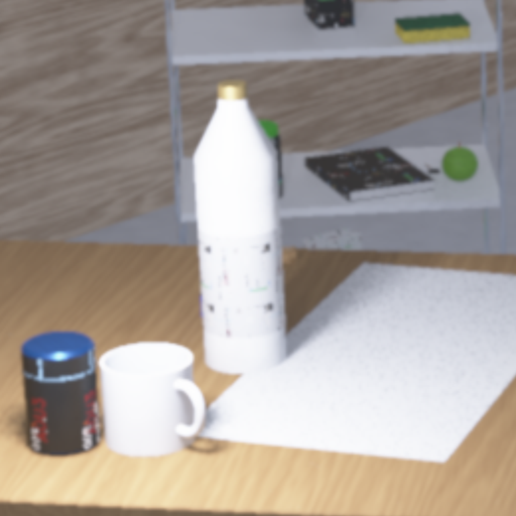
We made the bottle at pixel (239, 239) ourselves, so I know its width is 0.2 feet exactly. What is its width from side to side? 0.2 feet
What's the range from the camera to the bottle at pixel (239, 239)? 7.1 feet.
